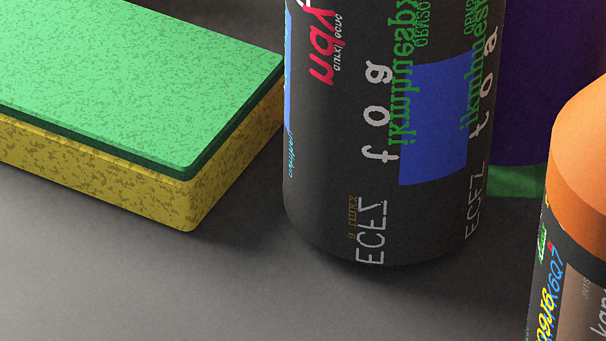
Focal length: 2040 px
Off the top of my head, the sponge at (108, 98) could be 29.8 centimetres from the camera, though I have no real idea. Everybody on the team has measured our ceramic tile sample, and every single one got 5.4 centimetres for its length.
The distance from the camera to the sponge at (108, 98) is 64.2 centimetres.
